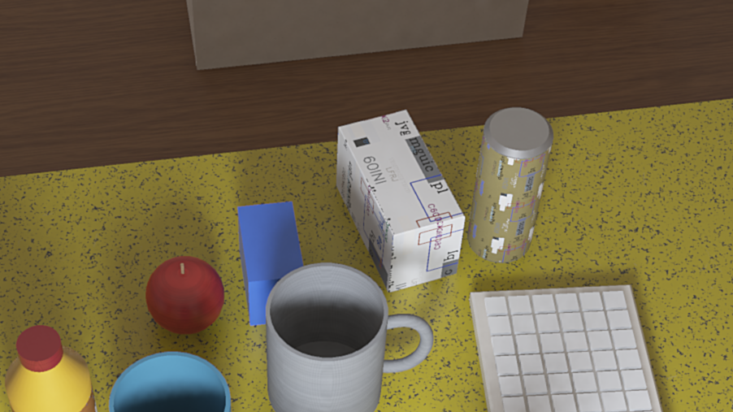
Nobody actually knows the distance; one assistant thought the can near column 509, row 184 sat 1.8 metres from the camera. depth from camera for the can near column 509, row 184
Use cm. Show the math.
True size ≈ 5.1 cm
Opposite edges: (476, 179), (541, 190)
Size in pixels = √((541 − 476)² + (190 − 179)²) = 66 px
Focal length ≈ 1430 px
Distance from the camera = focal length × true size / size in pixels = 1430 × 5.1 / 66 = 110.5 cm
